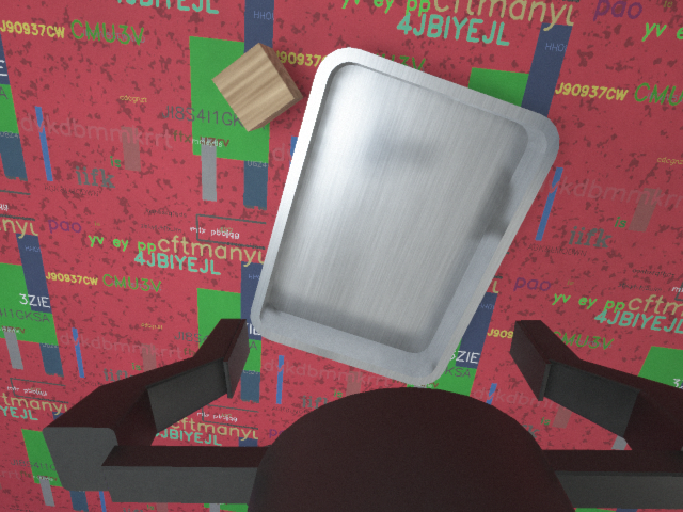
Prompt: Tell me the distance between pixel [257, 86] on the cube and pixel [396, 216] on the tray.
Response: 0.13 m

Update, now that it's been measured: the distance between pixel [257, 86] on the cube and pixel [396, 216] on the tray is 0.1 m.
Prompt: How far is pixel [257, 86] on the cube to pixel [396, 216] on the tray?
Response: 0.1 m

